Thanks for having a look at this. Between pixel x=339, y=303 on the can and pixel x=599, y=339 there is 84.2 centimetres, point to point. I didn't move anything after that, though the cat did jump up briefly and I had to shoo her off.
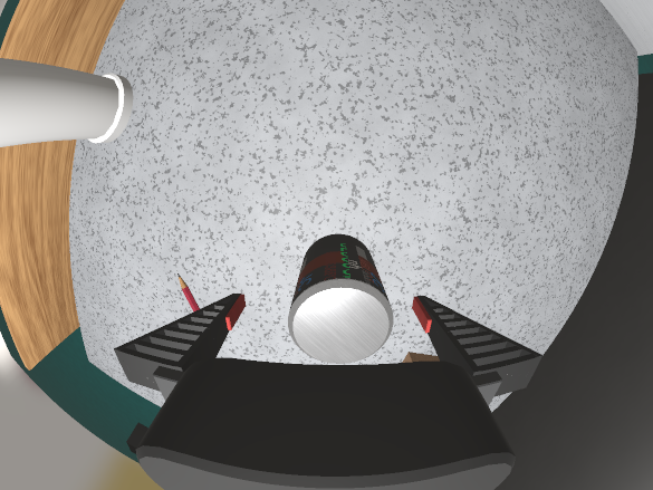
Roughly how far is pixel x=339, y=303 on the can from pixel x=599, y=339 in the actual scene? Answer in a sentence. It comes to 84.2 centimetres.
